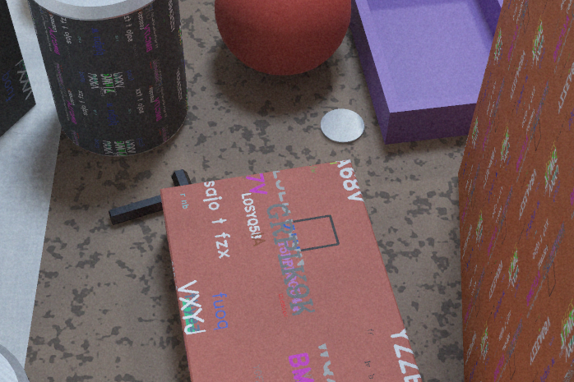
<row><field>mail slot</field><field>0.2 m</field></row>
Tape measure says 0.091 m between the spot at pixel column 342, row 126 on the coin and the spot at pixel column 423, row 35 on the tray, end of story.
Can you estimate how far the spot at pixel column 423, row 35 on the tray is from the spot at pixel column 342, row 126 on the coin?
0.091 m.

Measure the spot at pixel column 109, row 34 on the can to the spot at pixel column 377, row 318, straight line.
0.183 m.

